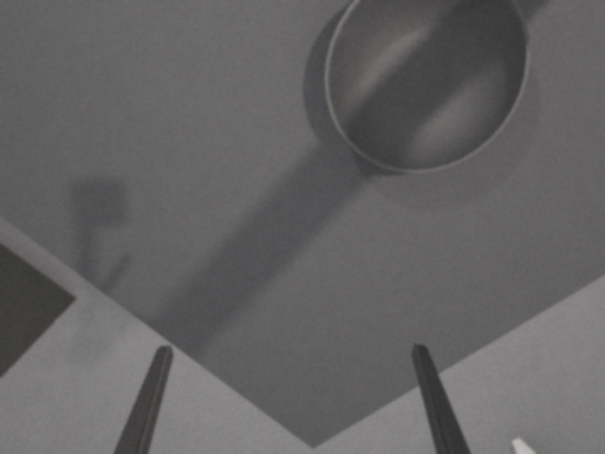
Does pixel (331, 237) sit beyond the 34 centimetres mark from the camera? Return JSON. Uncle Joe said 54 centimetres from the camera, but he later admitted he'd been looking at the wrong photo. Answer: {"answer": true}
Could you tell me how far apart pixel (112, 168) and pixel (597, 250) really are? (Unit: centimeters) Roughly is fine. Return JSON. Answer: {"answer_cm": 54}
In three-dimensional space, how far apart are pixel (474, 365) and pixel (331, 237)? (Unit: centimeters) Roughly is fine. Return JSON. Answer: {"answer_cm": 146}
